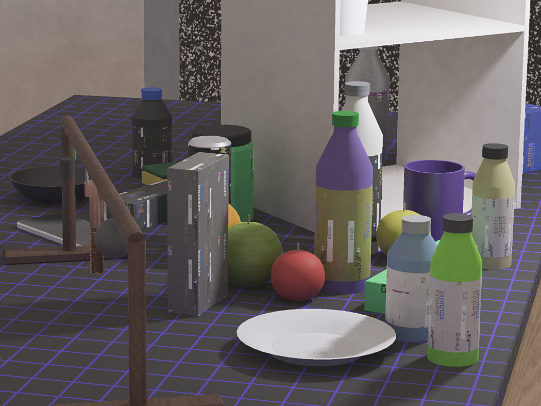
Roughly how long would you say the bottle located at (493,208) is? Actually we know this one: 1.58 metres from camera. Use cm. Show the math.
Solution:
Depth = 158.0 cm (your figure)
Edges: (490, 268), (495, 143)
Size in the image = sqrt((495 - 490)**2 + (268 - 143)**2) = 125 px
Focal length ~ 1790 px
Physical size = depth * size in the image / focal length = 158.0 * 125 / 1790 = 11.0 cm
